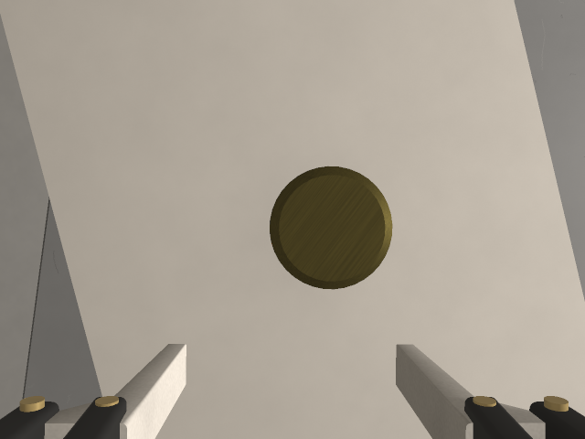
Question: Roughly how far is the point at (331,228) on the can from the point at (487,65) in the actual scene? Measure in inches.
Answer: ~8.3 inches.

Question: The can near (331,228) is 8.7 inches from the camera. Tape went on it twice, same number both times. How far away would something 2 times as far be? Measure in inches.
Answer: 17.4 inches.

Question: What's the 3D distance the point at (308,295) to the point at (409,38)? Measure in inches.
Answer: ~8.3 inches.

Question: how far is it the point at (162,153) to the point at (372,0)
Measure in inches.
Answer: ~7.8 inches.

